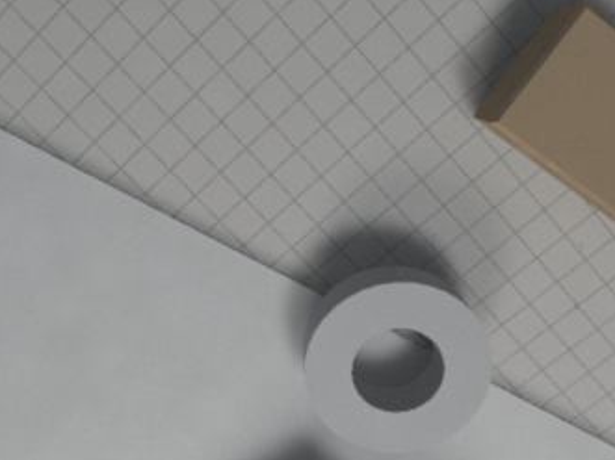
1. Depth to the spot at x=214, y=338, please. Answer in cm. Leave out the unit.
25.4
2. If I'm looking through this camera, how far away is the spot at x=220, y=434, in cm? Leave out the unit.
26.4
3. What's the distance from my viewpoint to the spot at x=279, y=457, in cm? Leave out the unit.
26.7
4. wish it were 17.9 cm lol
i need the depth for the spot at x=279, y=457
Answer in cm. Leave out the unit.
26.7
